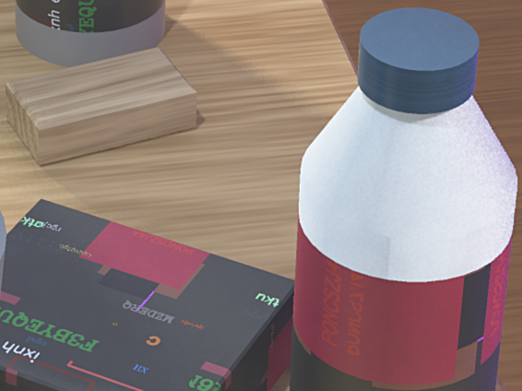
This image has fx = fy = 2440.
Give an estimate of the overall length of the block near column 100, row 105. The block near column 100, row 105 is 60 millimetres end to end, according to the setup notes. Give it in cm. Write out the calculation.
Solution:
True span = 6.0 cm, as given
No estimate is needed, so the answer is 6.0 cm.
